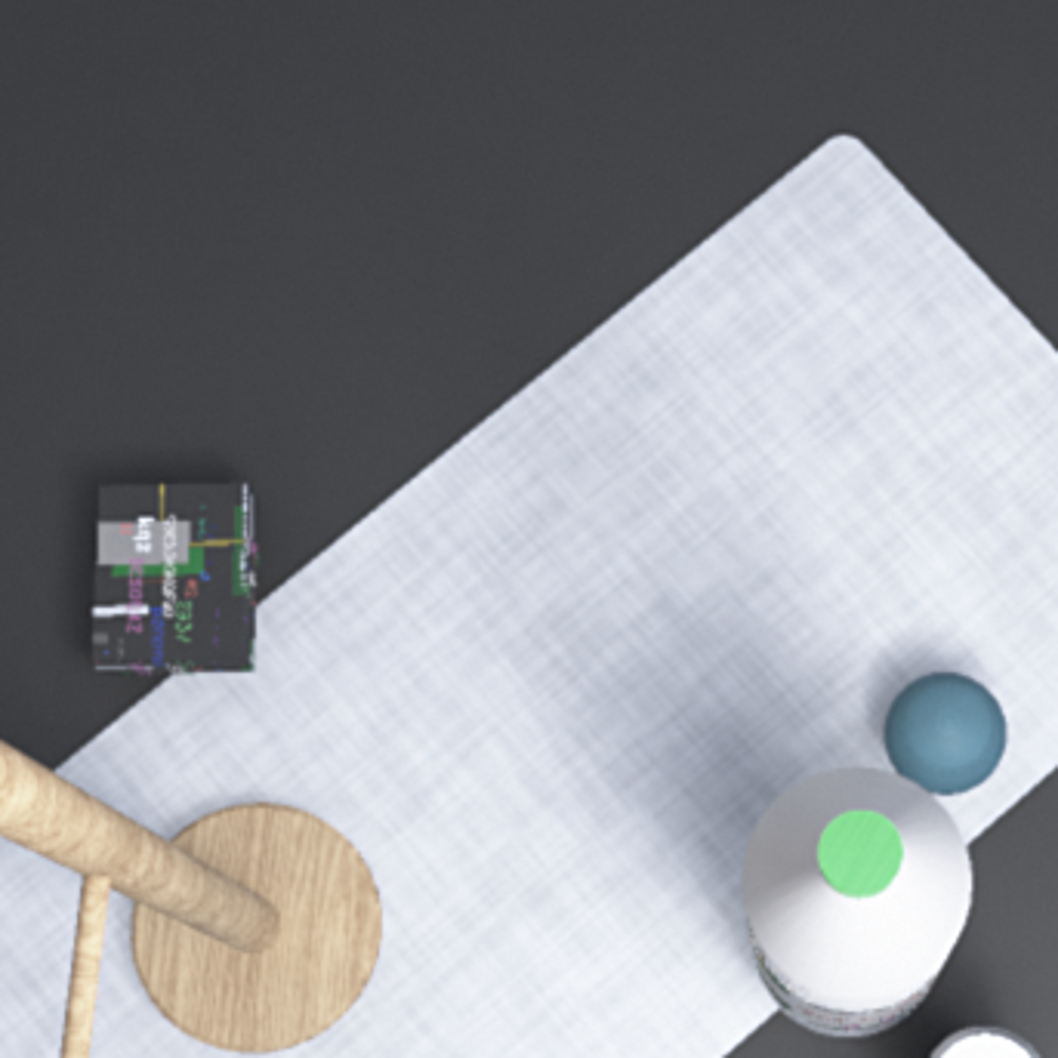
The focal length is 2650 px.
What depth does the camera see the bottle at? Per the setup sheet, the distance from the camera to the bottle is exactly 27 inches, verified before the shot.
27 inches
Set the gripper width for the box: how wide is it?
About 2.1 inches
